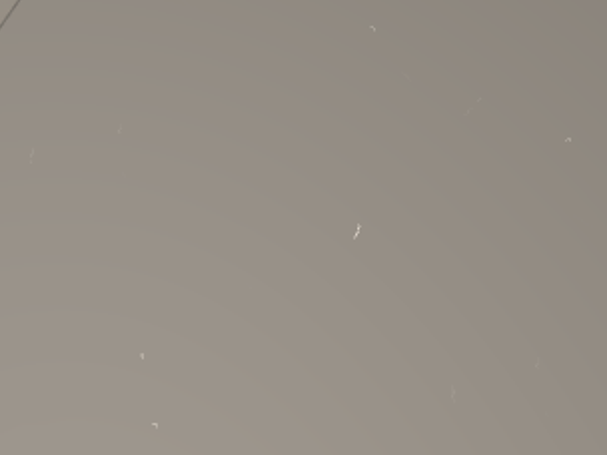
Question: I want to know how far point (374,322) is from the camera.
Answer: Around 34.9 centimeters.

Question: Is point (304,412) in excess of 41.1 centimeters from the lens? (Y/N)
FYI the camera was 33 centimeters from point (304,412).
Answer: N.

